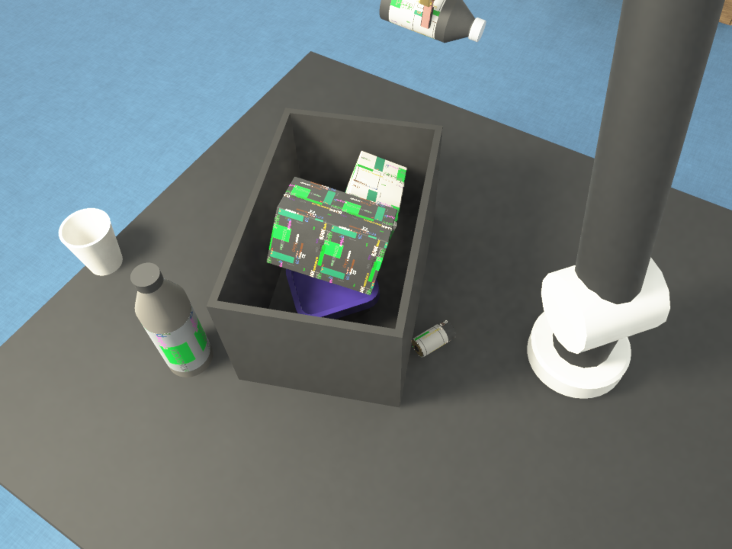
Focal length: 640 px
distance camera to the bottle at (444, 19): 87.6 cm.
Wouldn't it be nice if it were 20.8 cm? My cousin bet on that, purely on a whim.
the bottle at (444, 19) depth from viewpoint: 87.6 cm.
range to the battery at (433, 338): 78.2 cm.
